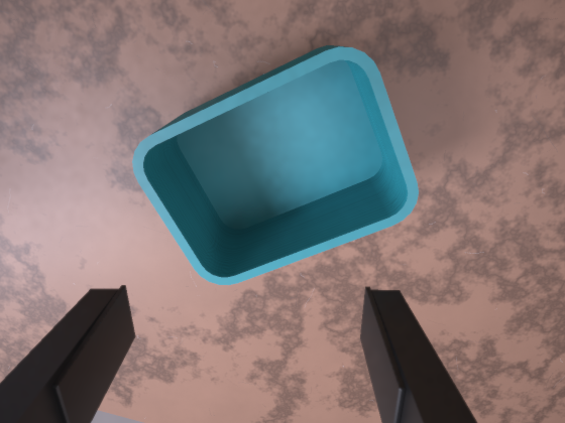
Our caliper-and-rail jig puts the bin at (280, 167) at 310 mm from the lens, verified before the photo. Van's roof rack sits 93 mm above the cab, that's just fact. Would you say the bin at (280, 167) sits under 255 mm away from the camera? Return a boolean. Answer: false
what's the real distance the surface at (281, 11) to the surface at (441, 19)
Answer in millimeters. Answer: approx. 115 mm
